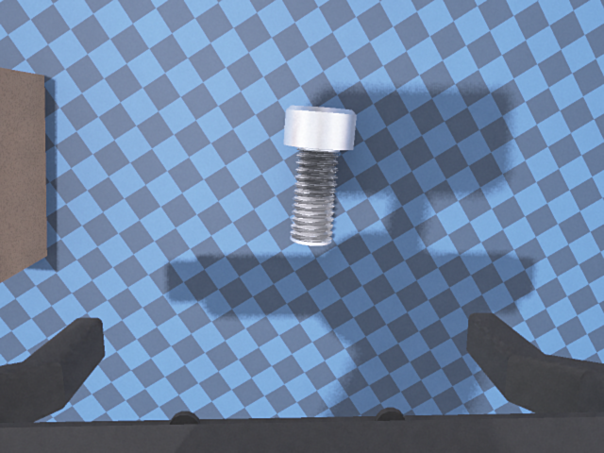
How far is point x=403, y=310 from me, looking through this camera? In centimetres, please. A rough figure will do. 26
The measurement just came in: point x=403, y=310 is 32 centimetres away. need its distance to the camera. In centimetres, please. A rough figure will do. 32
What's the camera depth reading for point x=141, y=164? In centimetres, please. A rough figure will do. 29
